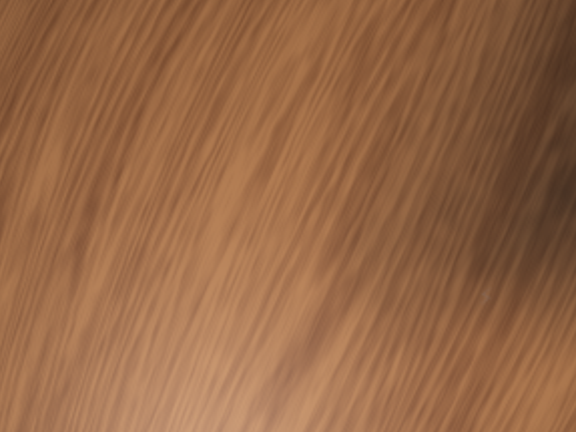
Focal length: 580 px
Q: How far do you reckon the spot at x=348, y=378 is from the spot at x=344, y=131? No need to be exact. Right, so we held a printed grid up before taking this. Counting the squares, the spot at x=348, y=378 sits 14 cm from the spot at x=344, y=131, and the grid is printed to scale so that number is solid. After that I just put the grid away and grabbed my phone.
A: 14 cm.
